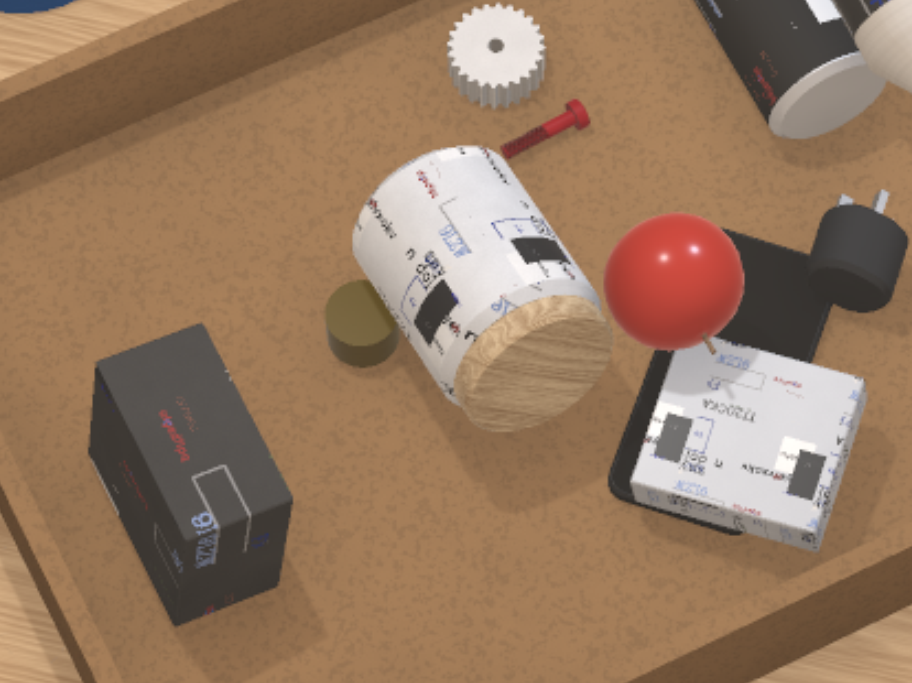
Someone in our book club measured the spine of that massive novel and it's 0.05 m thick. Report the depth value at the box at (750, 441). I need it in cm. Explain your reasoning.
Physical span ≈ 9.2 cm
Edge pixels: (654, 413), (845, 466)
Apparent span = √((845 - 654)² + (466 - 413)²) = 198 px
Focal length ≈ 4450 px
Distance from the camera = focal length × physical span / apparent span = 4450 × 9.2 / 198 = 206.8 cm
